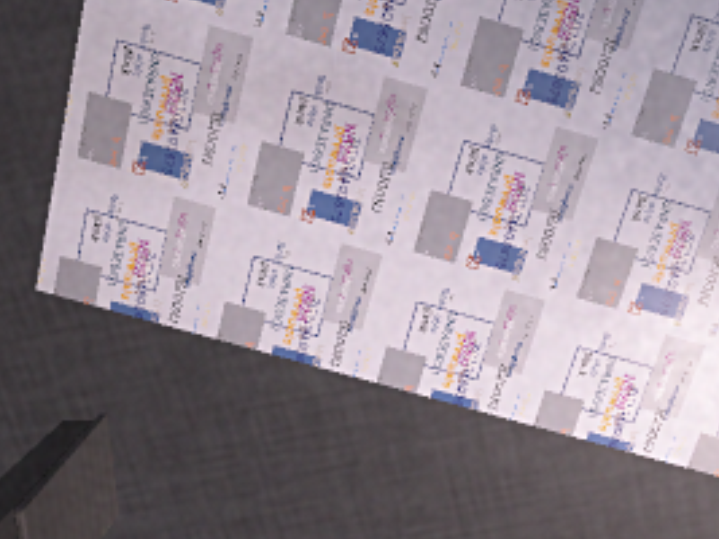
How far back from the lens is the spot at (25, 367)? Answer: That's 33.5 cm.
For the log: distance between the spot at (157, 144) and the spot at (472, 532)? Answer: 19.5 cm
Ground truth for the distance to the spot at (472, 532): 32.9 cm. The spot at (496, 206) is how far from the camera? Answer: 28.9 cm from the camera.
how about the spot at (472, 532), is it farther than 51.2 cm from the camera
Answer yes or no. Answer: no
